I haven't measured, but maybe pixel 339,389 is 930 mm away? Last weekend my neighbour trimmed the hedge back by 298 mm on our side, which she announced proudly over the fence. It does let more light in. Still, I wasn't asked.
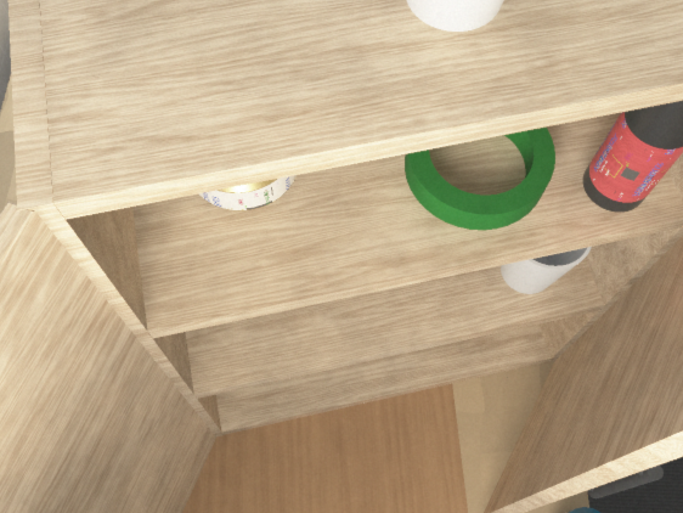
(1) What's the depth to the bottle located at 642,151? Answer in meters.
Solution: Around 0.456 m.
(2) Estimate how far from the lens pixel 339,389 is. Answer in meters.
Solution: The camera is 0.83 m from pixel 339,389.
